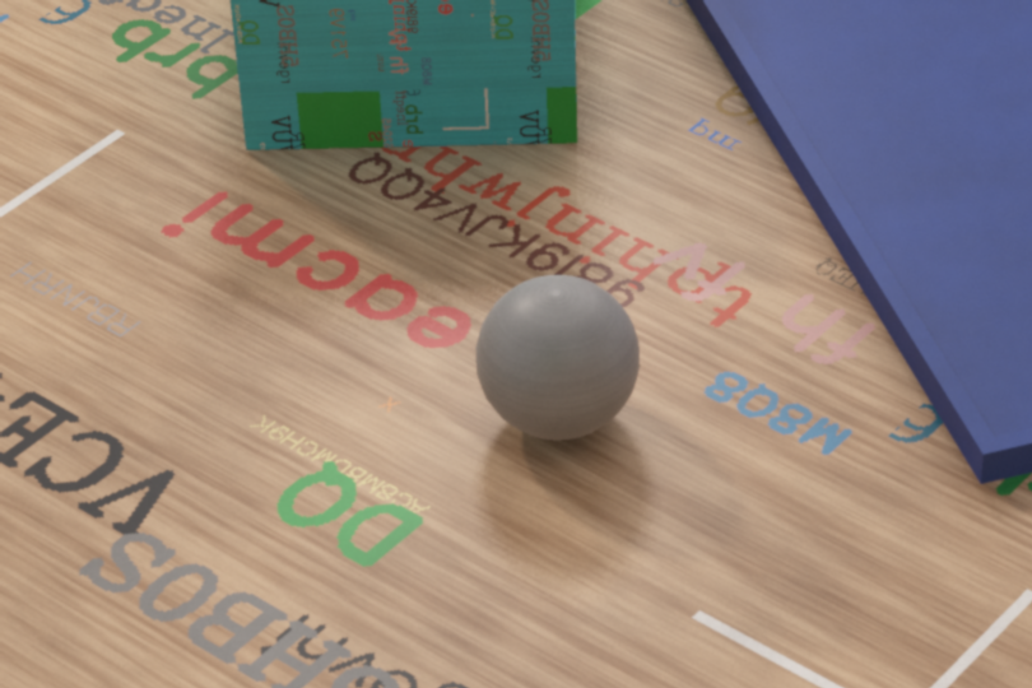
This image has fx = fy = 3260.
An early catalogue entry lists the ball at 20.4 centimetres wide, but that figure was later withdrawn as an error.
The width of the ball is 4.2 centimetres.
